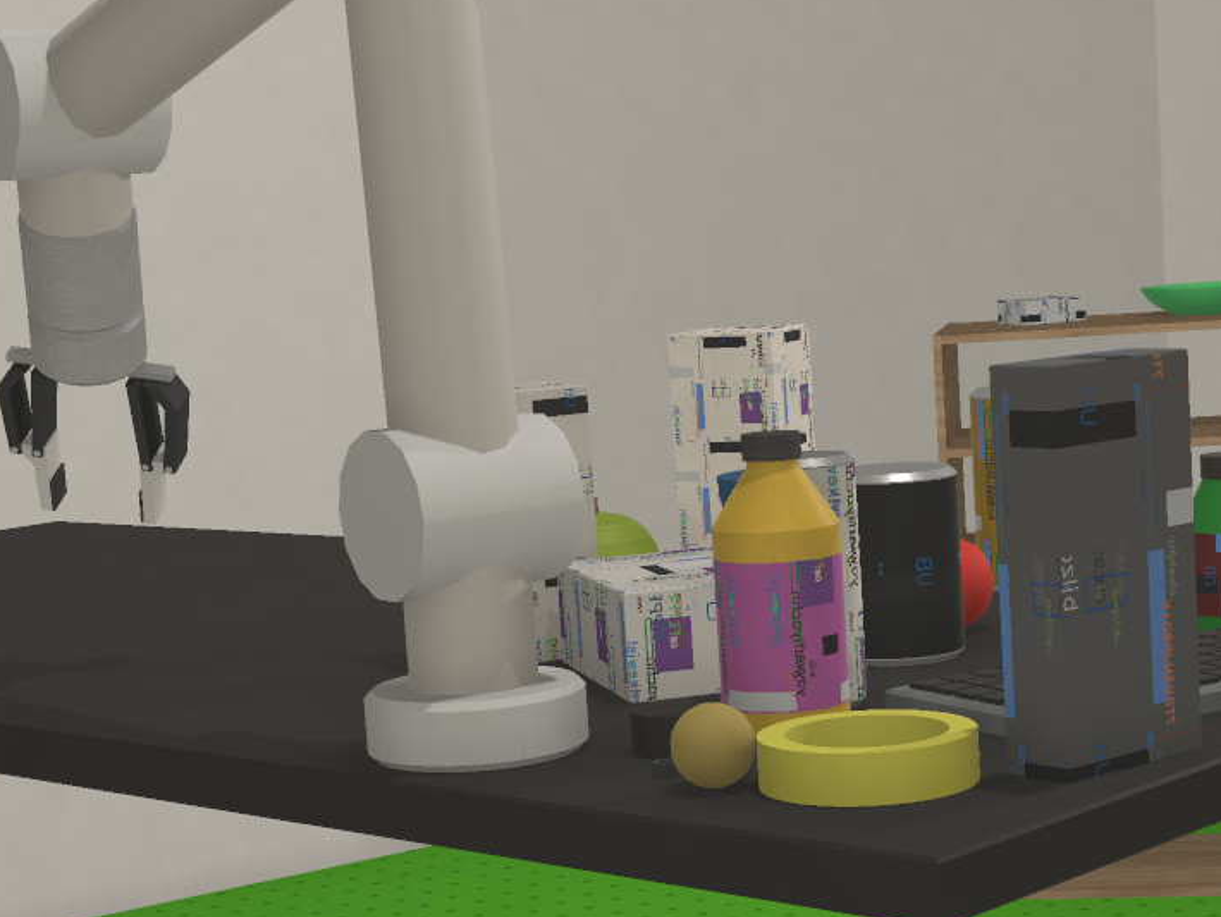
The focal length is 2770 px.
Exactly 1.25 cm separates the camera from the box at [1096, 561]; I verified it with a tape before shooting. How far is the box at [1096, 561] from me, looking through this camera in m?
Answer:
About 1.25 m, going by the photo. Is 1.25 cm a typo?
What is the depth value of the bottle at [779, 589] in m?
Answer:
The camera is 1.37 m from the bottle at [779, 589].
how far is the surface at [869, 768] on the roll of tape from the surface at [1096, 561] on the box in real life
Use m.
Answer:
I get 0.14 m.
